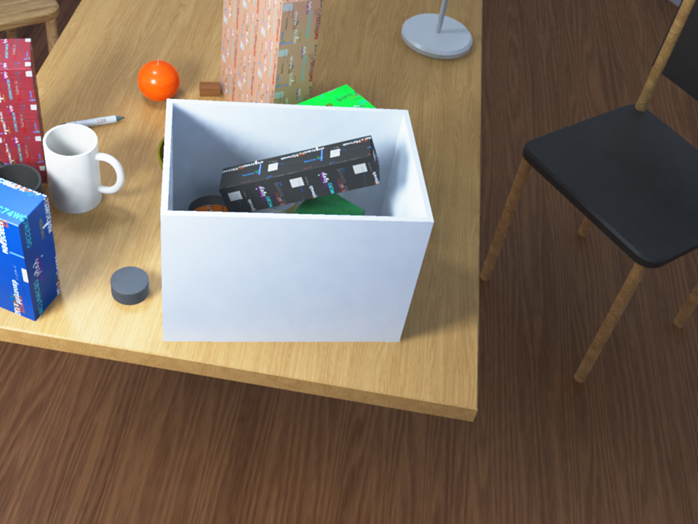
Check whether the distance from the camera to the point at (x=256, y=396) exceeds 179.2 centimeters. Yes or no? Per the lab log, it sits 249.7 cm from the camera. yes
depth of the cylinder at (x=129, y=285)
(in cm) The camera is 135.5 centimeters from the cylinder at (x=129, y=285).
